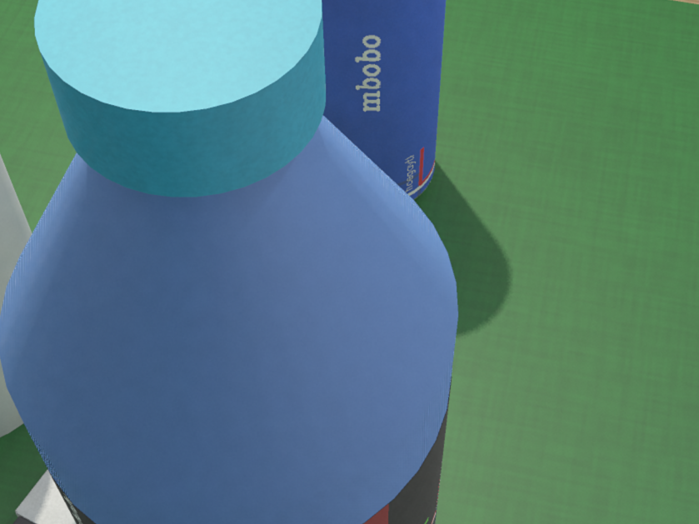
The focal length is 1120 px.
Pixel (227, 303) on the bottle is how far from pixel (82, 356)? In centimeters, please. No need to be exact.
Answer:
approx. 2 centimeters
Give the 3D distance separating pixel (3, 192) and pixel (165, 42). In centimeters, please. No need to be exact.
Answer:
approx. 25 centimeters
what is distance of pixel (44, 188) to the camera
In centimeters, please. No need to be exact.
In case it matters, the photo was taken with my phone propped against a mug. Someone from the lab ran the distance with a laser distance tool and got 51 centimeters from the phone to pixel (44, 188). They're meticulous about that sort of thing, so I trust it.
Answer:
51 centimeters
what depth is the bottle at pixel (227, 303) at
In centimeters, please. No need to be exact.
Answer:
approx. 14 centimeters
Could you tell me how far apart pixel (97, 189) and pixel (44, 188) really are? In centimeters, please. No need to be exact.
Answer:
approx. 38 centimeters
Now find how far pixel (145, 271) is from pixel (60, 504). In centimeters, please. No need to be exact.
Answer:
approx. 29 centimeters
